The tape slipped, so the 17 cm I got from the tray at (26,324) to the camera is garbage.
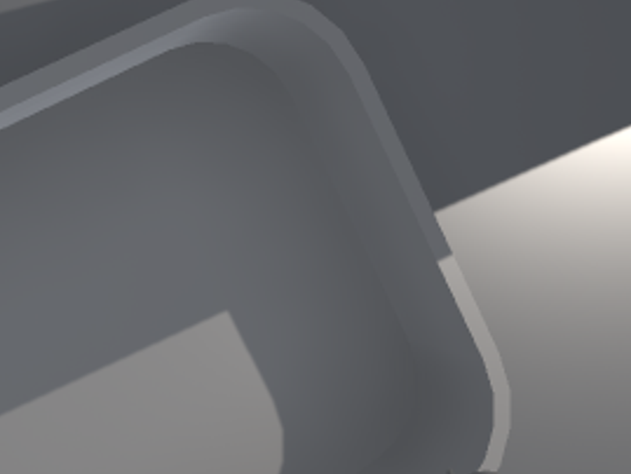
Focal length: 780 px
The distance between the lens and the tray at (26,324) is 17.6 cm.
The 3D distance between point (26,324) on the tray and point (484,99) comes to 13.7 cm.
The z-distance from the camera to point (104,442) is 18.4 cm.
